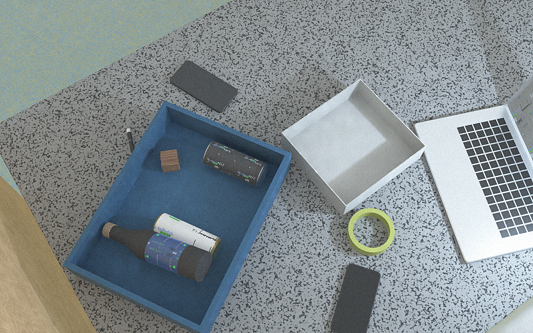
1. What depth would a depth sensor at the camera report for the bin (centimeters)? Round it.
Around 131 centimetres
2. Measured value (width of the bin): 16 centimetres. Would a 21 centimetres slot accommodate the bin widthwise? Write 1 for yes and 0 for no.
1
